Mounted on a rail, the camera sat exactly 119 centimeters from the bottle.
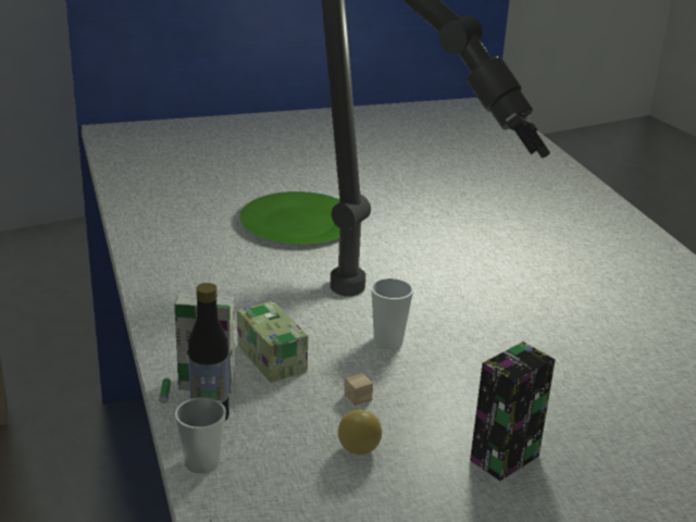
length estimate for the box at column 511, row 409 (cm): 16
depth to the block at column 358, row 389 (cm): 128
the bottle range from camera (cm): 119
